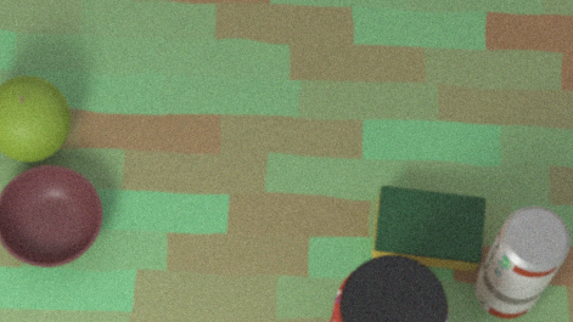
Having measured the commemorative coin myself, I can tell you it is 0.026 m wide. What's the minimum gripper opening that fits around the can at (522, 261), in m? 0.051 m.
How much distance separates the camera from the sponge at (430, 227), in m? 1.232 m.
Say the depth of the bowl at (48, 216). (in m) 1.253 m.
